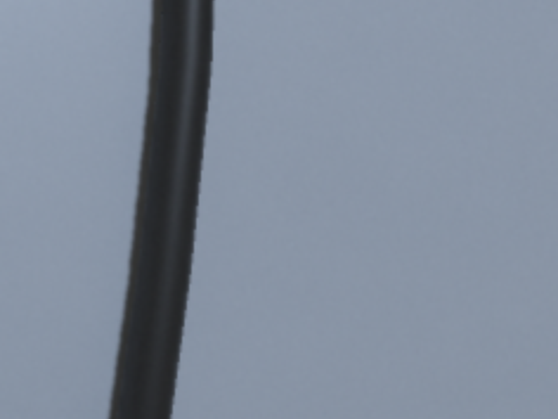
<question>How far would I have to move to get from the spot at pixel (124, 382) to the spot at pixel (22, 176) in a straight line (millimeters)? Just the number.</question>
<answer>26</answer>
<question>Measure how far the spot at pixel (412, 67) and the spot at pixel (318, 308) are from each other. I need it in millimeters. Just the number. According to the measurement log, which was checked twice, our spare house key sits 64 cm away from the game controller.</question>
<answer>35</answer>
